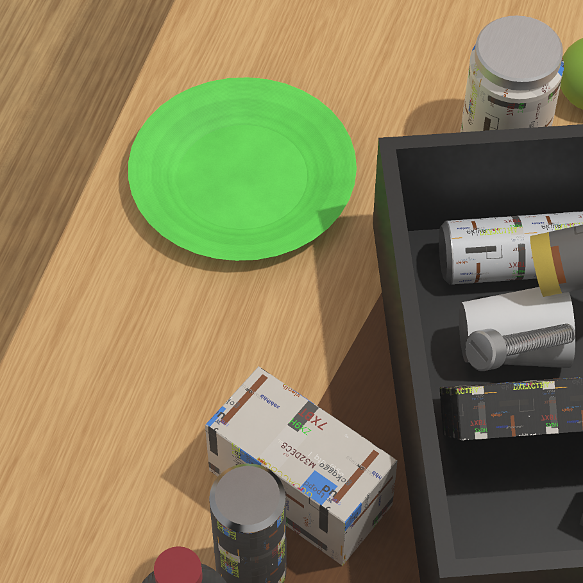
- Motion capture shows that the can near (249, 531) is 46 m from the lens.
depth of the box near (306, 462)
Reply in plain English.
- Somewhere near 49.2 inches.
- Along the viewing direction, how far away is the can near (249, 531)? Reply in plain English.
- I think there's been a mix-up: it looks like 45.7 inches, not 46 m.
